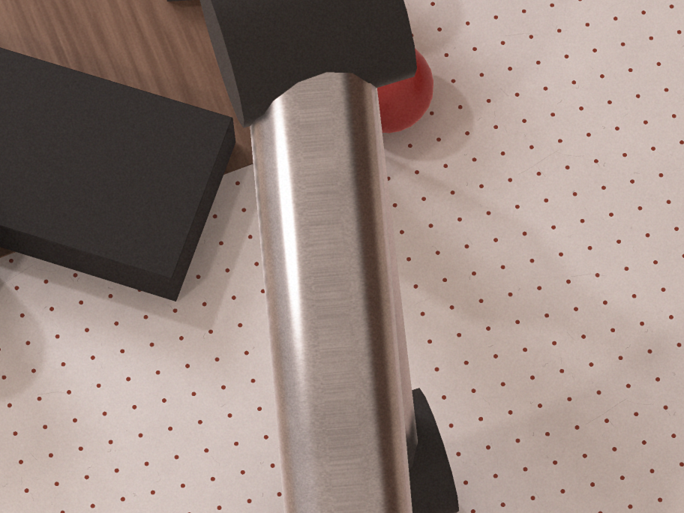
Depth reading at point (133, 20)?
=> 7.9 feet.
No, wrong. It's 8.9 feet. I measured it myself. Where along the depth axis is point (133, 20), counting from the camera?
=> 8.9 feet.
